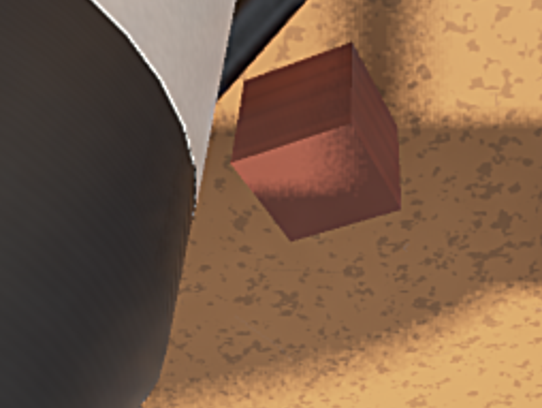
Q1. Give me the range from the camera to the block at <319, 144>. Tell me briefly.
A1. The depth at the block at <319, 144> is 0.139 m.

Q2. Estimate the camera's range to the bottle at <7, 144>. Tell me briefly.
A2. The depth of the bottle at <7, 144> is 0.043 m.

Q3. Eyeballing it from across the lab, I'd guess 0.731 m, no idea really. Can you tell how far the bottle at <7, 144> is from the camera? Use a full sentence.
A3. The camera is separated from the bottle at <7, 144> by 0.043 m.

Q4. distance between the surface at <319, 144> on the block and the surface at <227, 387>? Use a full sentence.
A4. The 3D distance between the surface at <319, 144> on the block and the surface at <227, 387> comes to 0.125 m.

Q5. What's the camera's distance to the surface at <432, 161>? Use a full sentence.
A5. Measured from the camera, the surface at <432, 161> is 0.171 m away.

